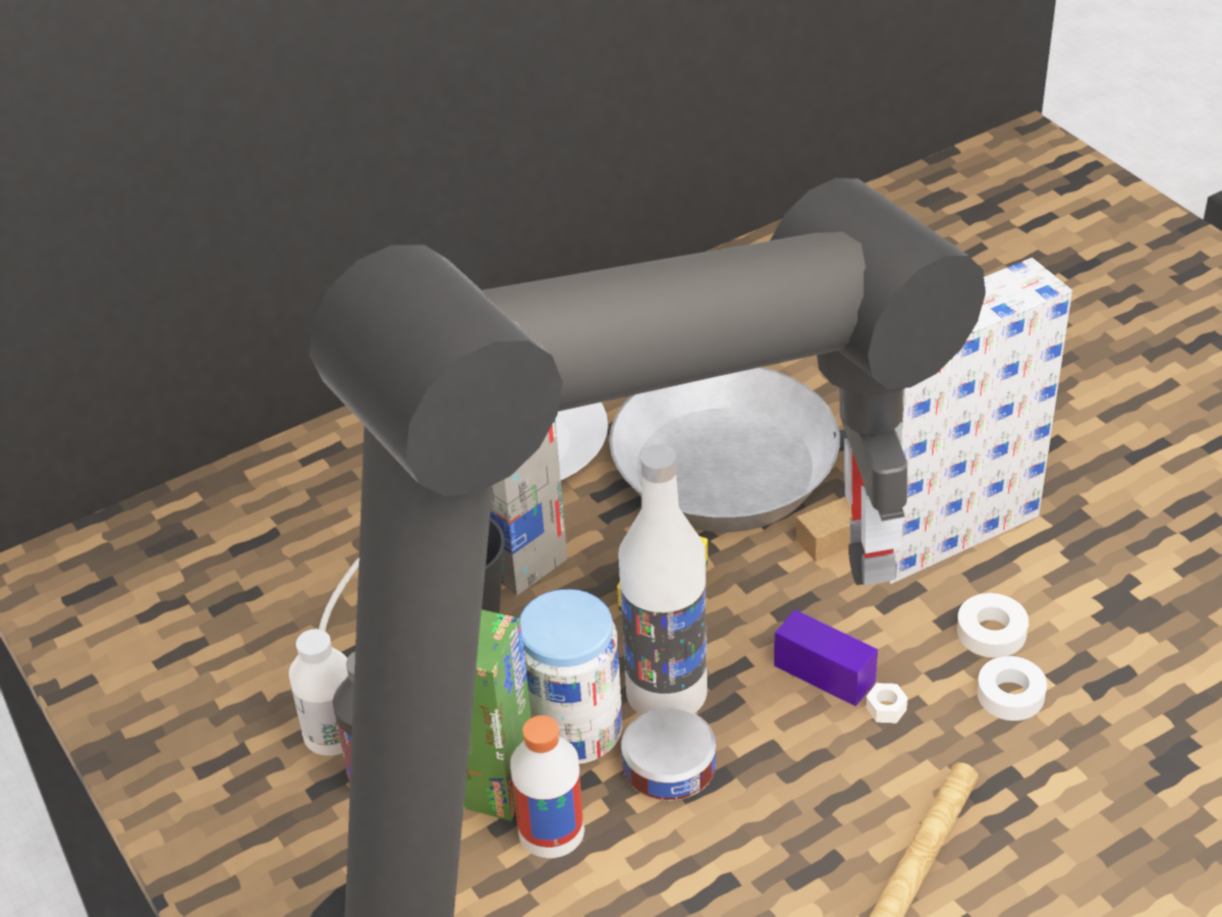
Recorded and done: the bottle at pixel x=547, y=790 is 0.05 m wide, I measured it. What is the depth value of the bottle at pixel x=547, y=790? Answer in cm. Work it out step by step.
Actual size = 5.0 cm, as given
Endpoints: (513, 789), (579, 783)
Size in the image = √((579 - 513)² + (789 - 783)²) = 66 px
Focal length ≈ 1960 px
Distance from the camera = focal length × actual size / size in the image = 1960 × 5.0 / 66 = 148.5 cm
